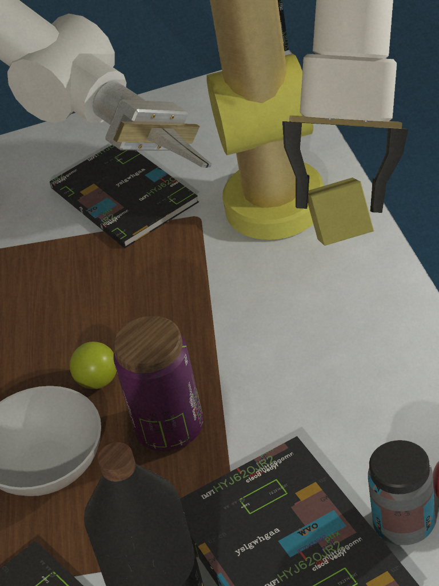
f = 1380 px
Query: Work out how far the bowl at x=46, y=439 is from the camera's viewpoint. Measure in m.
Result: around 1.6 meters
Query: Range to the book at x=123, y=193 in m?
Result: around 1.9 meters
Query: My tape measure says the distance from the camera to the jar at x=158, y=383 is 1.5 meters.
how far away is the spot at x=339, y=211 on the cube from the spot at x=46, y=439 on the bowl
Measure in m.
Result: around 0.52 meters
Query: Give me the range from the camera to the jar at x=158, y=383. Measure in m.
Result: 1.5 meters
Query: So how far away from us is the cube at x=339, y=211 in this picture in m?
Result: around 1.3 meters
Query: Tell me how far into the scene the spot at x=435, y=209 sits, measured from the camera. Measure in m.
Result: around 3.11 meters
